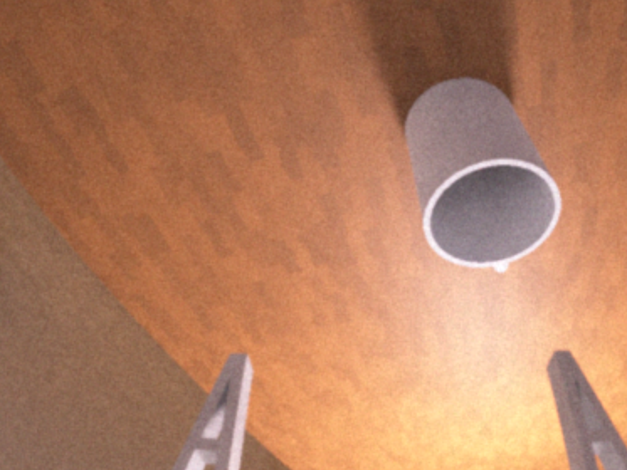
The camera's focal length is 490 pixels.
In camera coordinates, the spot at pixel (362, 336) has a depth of 47.9 cm.
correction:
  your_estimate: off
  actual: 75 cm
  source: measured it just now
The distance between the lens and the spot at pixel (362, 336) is 75 cm.
